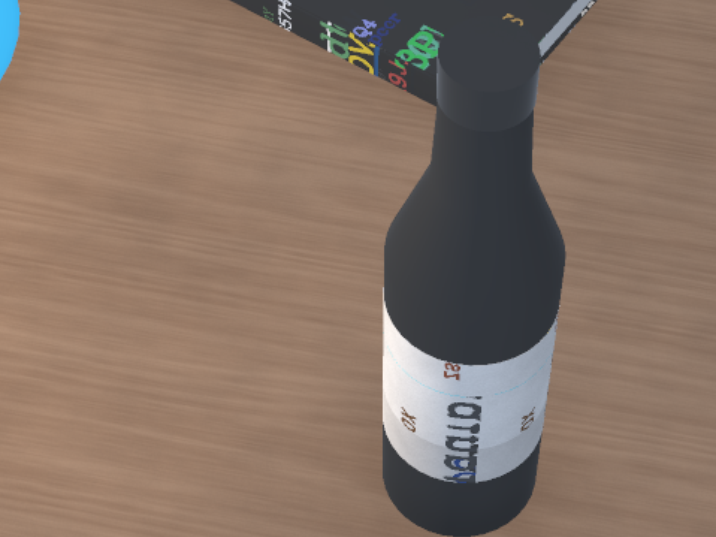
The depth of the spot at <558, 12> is 86.4cm.
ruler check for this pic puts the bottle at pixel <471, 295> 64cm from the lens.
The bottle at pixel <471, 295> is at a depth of 64cm.
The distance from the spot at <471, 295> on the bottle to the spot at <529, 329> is 3.1cm.
